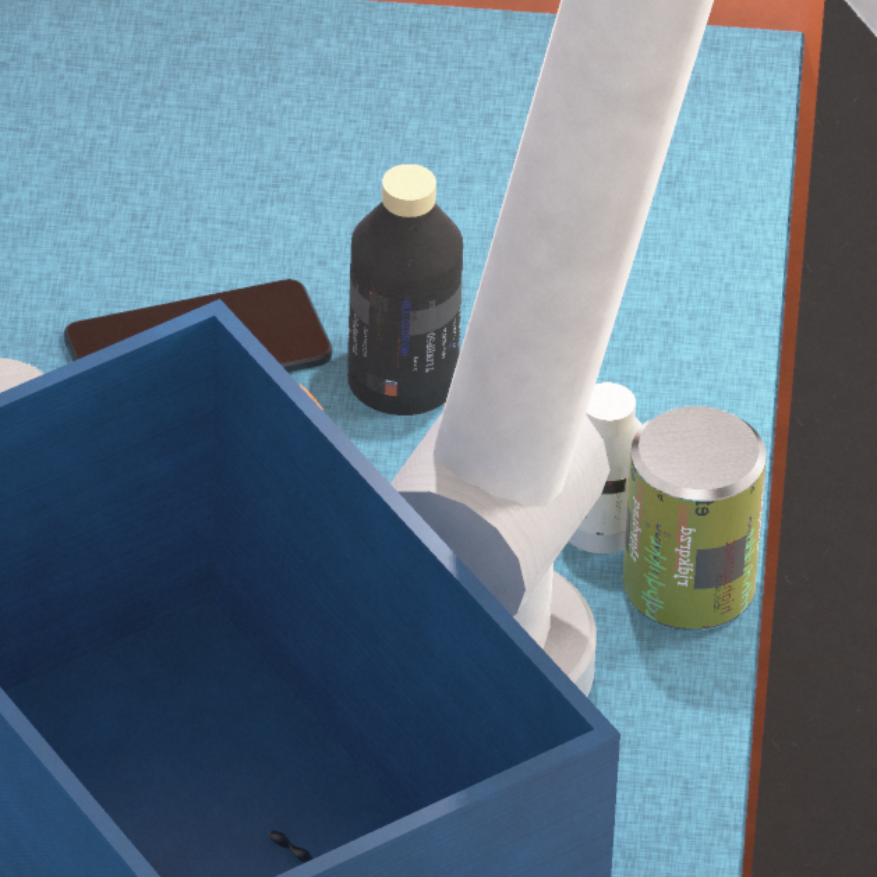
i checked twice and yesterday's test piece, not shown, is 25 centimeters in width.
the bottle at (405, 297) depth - 422 centimeters
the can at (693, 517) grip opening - 7 centimeters
